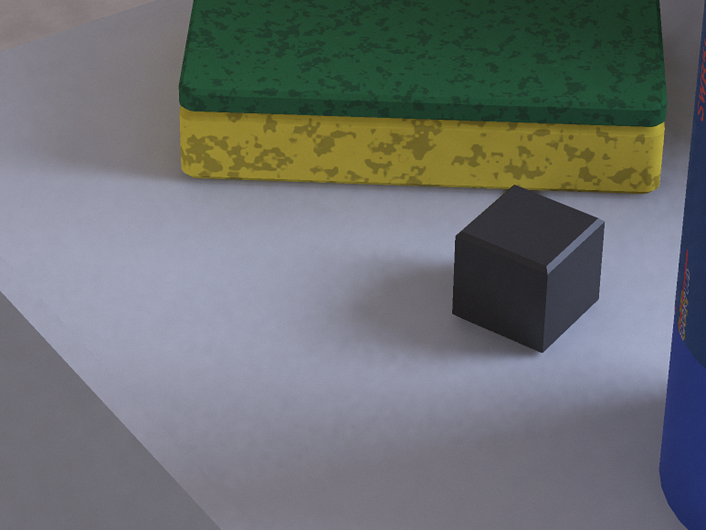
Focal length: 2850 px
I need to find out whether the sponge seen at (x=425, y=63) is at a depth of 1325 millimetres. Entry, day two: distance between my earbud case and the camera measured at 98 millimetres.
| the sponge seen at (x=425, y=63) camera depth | 635 millimetres. |
